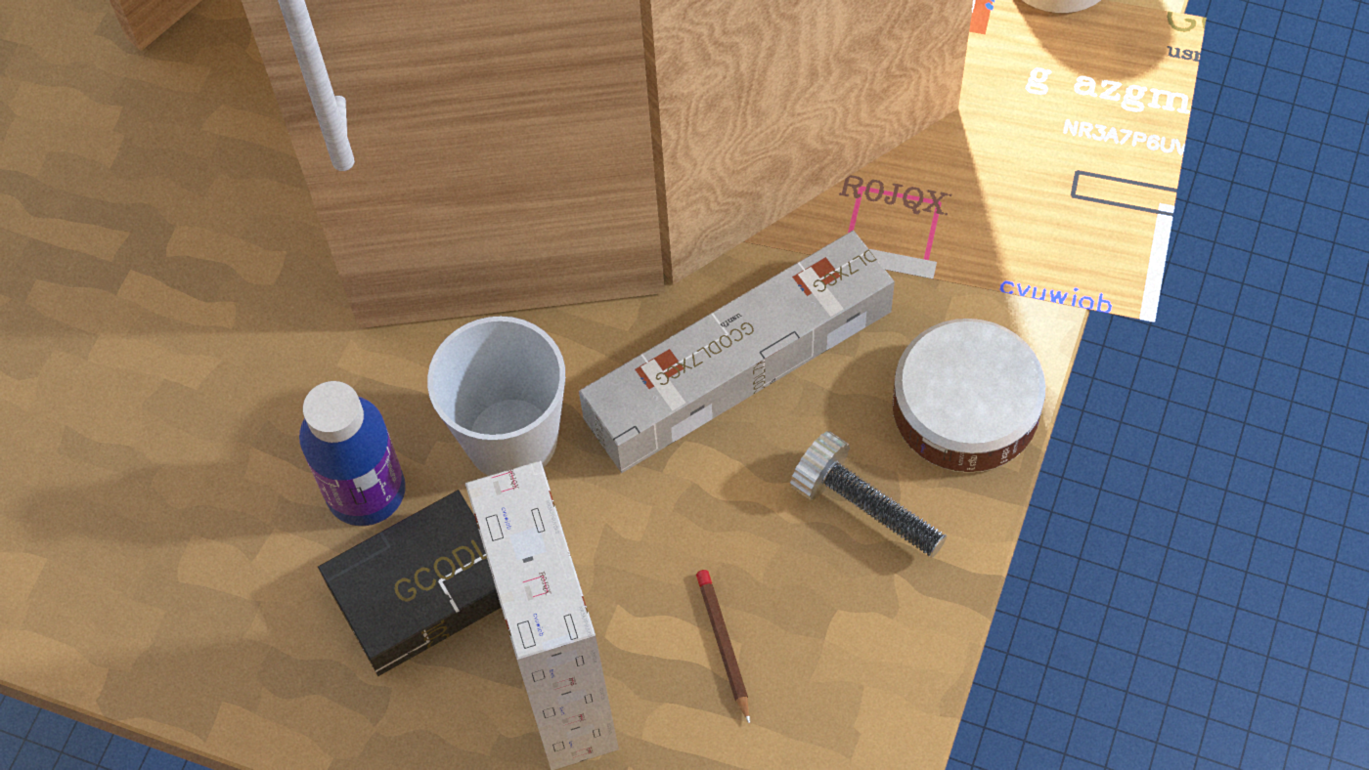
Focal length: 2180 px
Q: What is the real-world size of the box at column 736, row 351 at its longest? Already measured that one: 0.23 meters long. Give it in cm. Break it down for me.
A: True size = 23.0 cm, as given
So the length is 23.0 cm.
